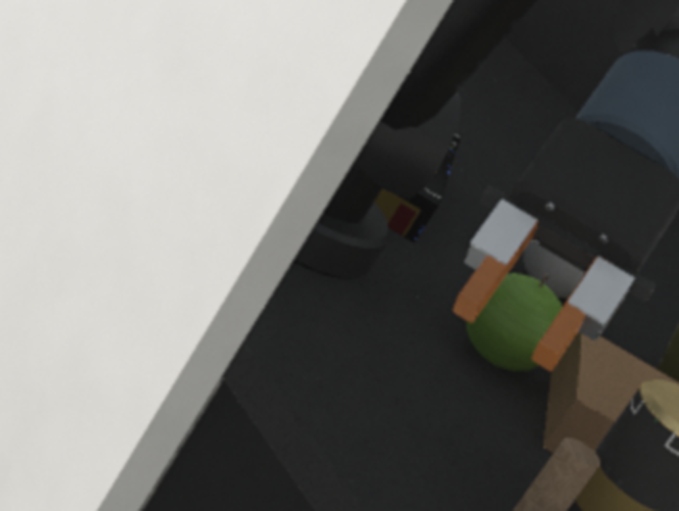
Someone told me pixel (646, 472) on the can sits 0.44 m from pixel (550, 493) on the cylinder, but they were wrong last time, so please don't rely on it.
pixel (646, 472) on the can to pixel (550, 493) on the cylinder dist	0.06 m.
